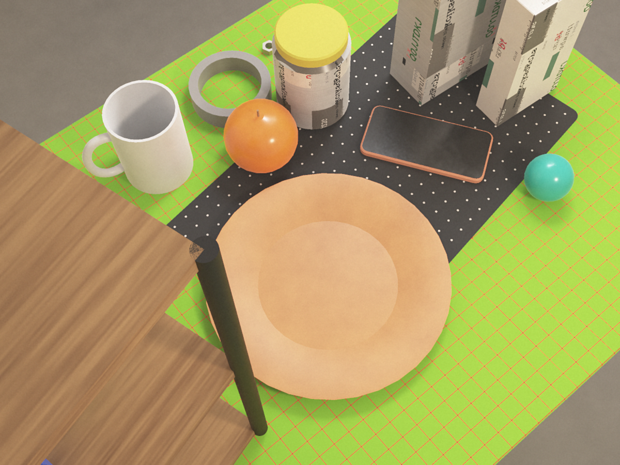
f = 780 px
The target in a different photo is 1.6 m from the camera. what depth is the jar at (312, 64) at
Approx. 0.817 m.

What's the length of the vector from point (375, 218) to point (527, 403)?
Approx. 0.249 m.

